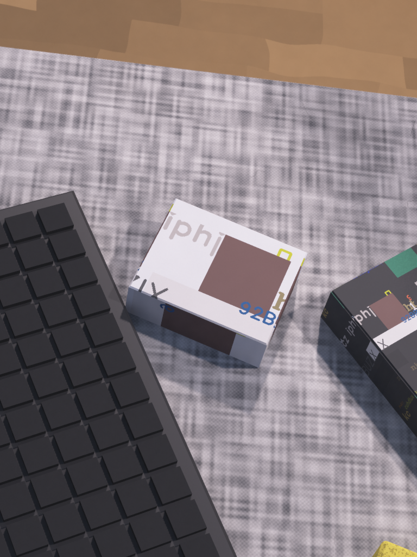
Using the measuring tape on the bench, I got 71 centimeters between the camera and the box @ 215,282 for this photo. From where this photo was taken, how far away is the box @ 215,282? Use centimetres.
71
